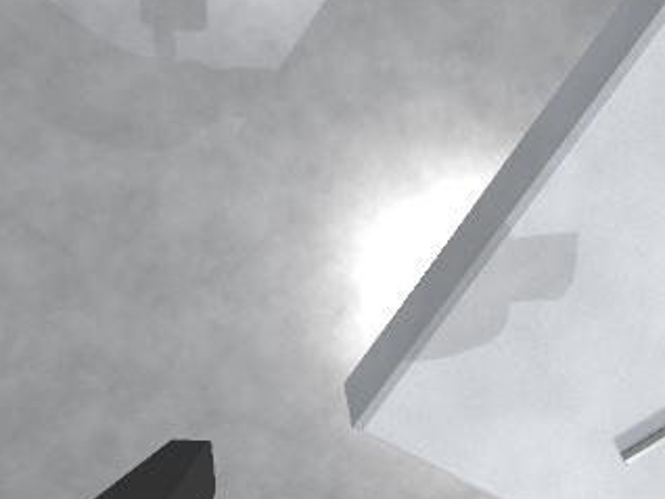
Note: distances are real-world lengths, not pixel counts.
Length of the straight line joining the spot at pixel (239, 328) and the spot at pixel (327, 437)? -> About 22.6cm.
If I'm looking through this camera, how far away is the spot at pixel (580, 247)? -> About 21.3cm.
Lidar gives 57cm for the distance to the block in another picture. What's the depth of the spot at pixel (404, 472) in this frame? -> About 136.5cm.
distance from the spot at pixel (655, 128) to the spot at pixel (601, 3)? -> About 100cm.
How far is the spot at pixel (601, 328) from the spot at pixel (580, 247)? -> About 2.5cm.
